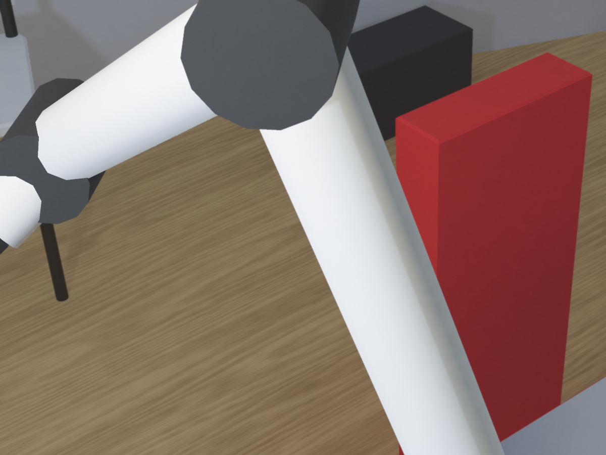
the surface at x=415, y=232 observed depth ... 630 mm
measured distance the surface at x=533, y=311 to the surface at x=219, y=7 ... 1576 mm
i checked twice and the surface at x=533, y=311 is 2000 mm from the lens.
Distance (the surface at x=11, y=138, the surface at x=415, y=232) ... 309 mm
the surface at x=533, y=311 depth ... 2000 mm
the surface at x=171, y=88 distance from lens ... 616 mm
